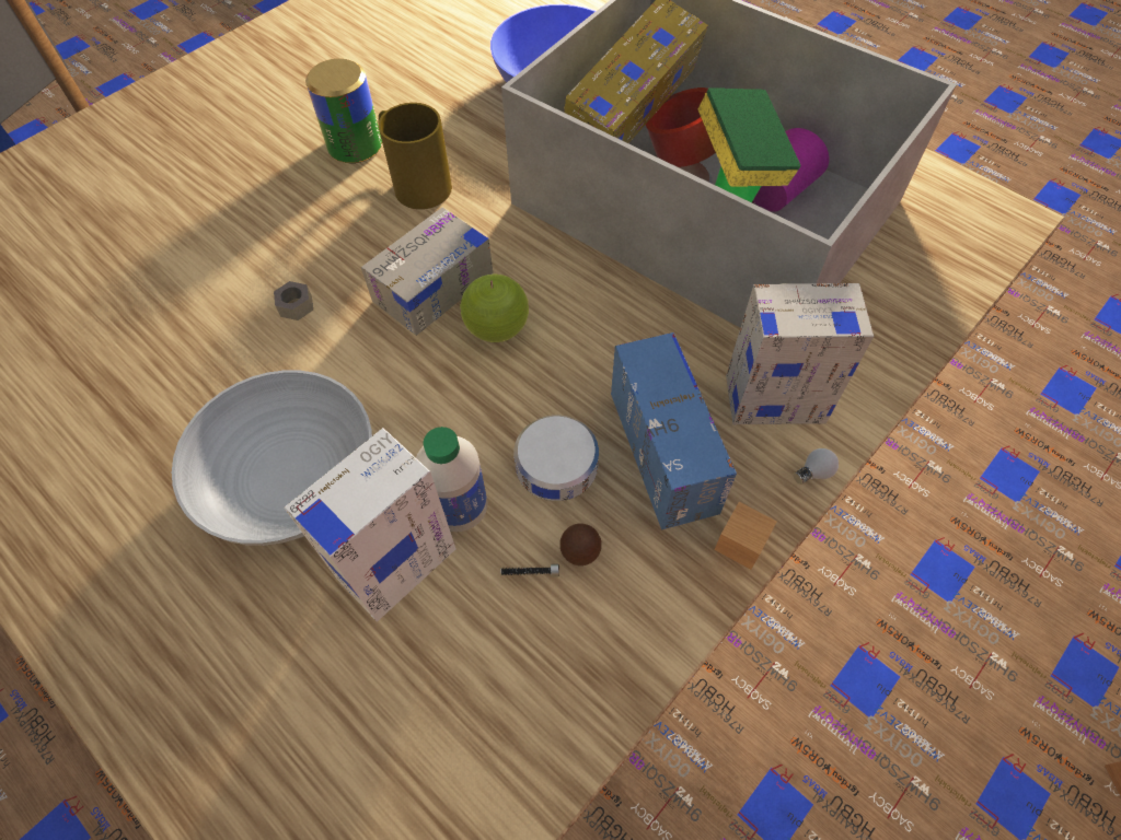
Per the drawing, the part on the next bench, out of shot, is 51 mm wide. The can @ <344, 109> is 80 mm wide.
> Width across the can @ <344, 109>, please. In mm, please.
It's 80 mm, as stated.
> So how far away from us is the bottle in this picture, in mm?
Depth: 777 mm.
